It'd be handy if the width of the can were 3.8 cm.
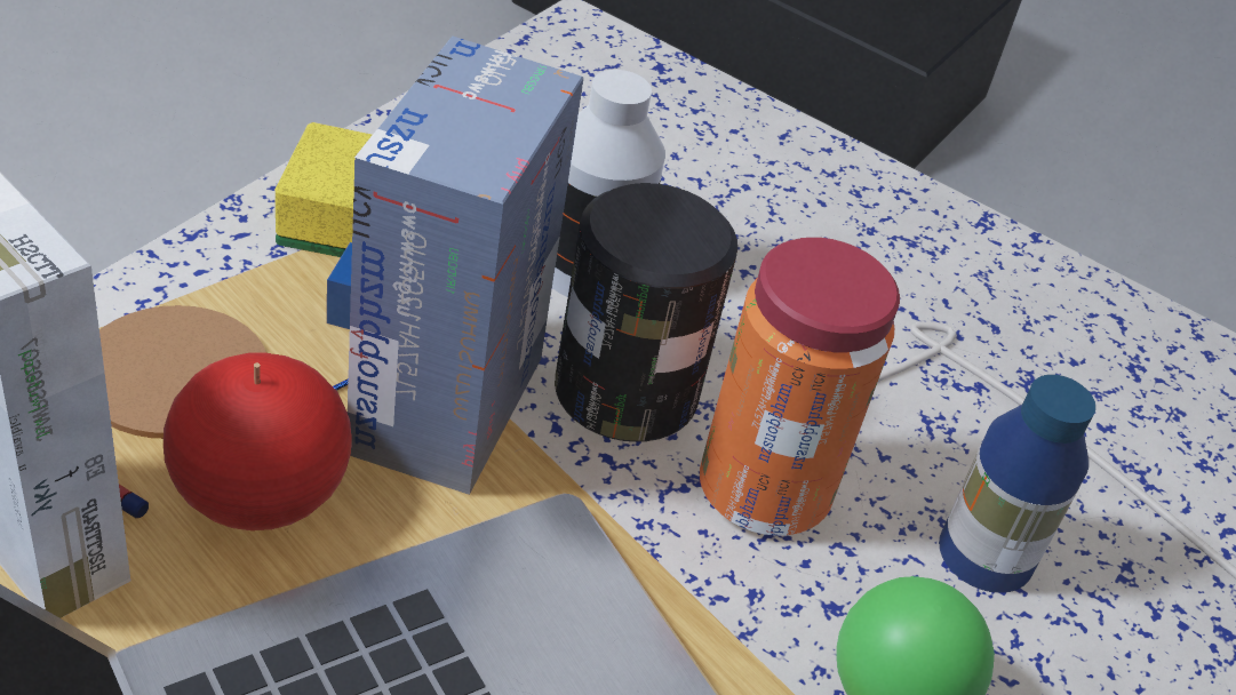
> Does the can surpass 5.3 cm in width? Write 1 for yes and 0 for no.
1
